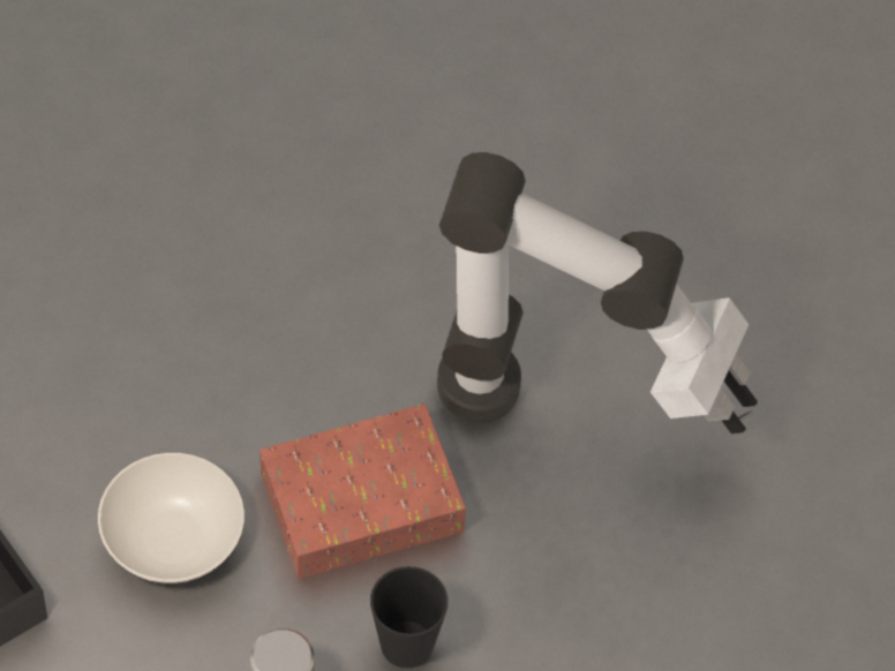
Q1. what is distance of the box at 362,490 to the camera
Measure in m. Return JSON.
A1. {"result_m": 3.91}

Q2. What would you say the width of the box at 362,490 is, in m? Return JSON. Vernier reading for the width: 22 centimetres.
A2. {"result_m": 0.22}

